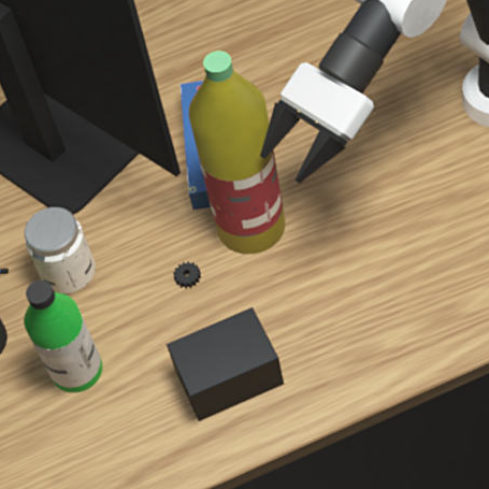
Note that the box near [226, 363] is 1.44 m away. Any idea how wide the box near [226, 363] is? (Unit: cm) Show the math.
Distance = 144.0 cm (from the question)
Edge pixels: (181, 383), (271, 343)
Span in pixels = sqrt((271 - 181)^2 + (383 - 343)^2) = 98 px
Focal length: about 1270 px
Physical span = distance * span in pixels / focal length = 144.0 * 98 / 1270 = 11.1 cm
